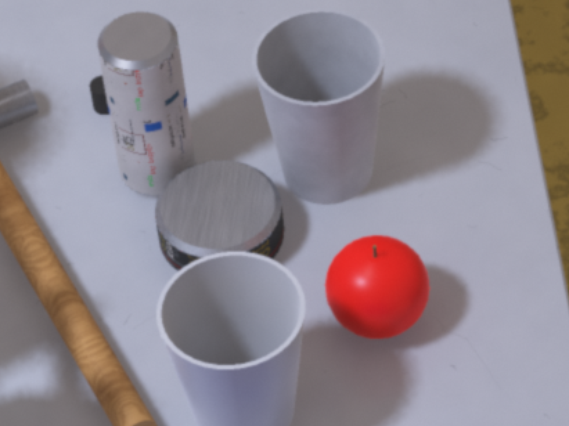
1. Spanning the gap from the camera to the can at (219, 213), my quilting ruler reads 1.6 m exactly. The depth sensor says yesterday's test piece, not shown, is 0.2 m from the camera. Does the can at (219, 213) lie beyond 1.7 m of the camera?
no
